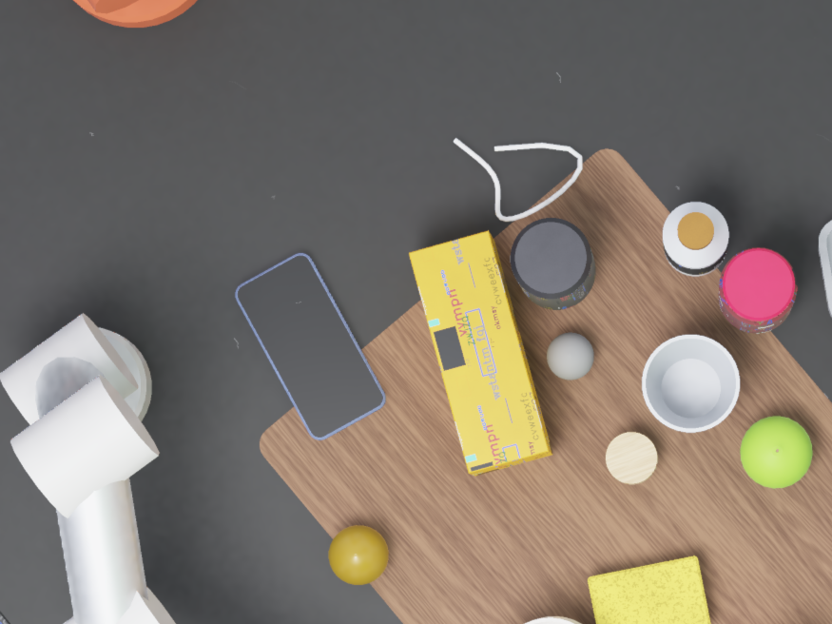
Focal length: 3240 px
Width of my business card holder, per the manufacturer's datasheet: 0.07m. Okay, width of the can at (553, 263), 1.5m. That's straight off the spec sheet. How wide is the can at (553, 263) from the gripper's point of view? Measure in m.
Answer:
Roughly 0.07m. The 1.5m figure must have the wrong number or unit.
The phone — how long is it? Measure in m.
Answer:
0.15m.
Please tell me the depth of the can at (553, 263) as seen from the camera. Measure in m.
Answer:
2.62m.
